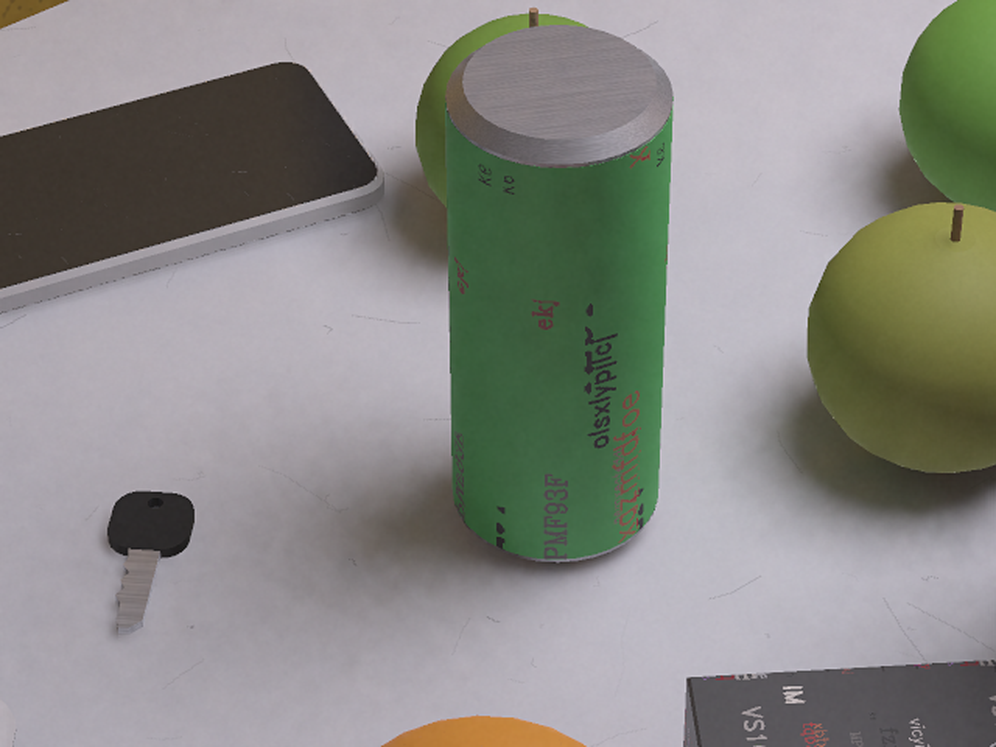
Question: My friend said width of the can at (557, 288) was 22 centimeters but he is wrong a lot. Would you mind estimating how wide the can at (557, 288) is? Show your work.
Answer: Distance from the camera ≈ 78.7 cm
Endpoints: (448, 293), (665, 293)
Size in the image = 665 − 448 = 217 px
Focal length ≈ 3270 px
Real size = distance from the camera × size in the image ÷ focal length = 78.7 × 217 ÷ 3270 = 5.2 cm
